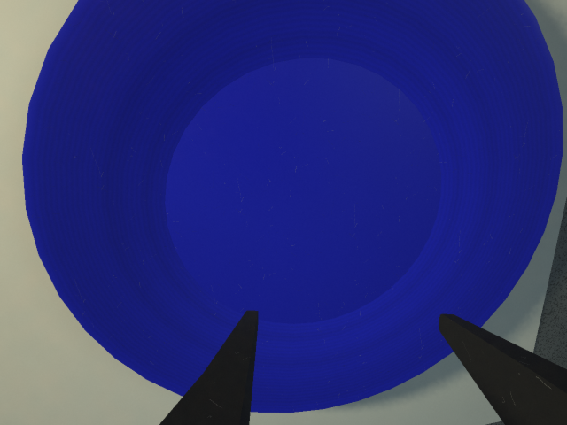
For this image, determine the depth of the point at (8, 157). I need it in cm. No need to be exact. It's 16 cm away.
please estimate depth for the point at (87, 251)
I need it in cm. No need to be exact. It's roughly 17 cm from the lens.
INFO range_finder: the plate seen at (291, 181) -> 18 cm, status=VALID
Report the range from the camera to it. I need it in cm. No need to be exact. It's 18 cm, as stated.
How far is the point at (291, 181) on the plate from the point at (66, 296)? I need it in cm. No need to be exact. Straight line: 13 cm.
